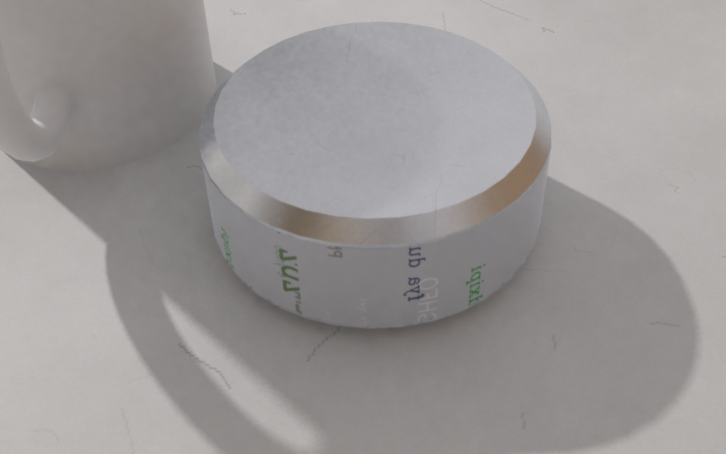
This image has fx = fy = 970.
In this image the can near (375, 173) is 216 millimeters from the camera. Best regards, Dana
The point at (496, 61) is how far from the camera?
246 millimeters
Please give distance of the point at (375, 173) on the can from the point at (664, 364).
78 millimeters
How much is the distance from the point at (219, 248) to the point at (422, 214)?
66 millimeters
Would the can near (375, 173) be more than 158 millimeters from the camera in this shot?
yes
